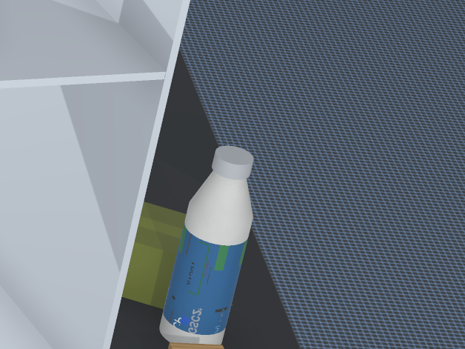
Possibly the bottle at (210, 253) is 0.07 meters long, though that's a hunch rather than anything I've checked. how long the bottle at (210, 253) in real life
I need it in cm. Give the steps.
Distance from the camera ≈ 258.6 cm
Opposite edges: (188, 342), (236, 146)
Size in the image = √((236 - 188)² + (342 - 146)²) = 202 px
Focal length ≈ 3350 px
True size = distance from the camera × size in the image / focal length = 258.6 × 202 / 3350 = 15.6 cm
